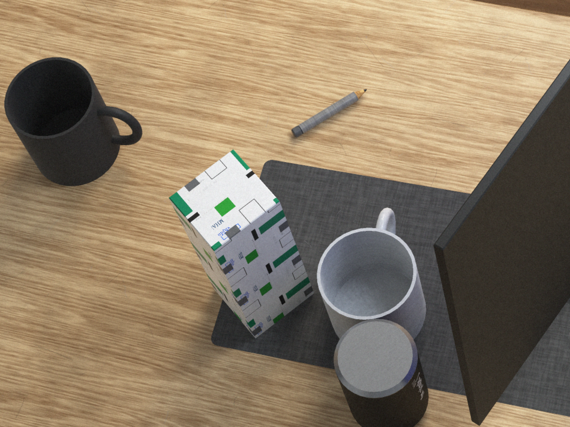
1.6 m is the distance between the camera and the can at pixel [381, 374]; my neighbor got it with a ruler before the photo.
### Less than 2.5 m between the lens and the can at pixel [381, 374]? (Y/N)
Y

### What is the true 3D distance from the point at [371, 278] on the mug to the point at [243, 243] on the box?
0.2 m

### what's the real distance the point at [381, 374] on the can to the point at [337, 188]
0.3 m

